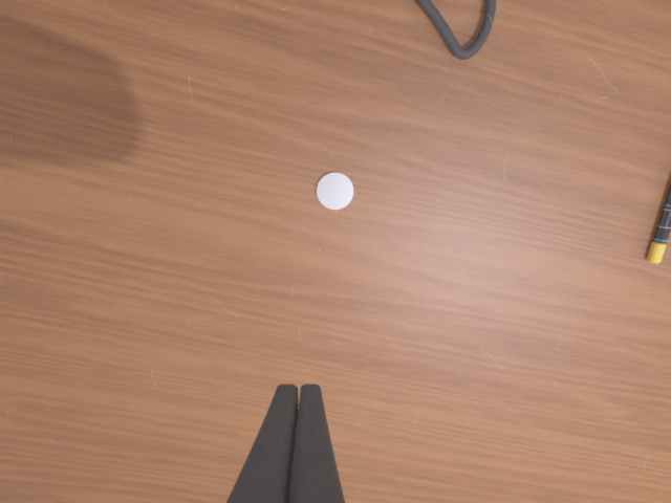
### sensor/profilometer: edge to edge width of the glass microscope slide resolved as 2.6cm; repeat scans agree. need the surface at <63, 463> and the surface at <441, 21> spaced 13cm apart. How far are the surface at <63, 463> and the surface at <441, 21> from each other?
42cm

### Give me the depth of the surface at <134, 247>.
27cm

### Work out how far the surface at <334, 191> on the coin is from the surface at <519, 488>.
31cm

